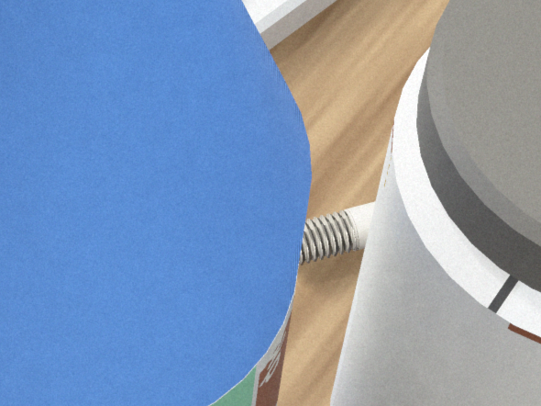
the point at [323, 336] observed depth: 35 cm.
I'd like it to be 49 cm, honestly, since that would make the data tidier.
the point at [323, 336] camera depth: 35 cm.
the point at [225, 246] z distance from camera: 19 cm.
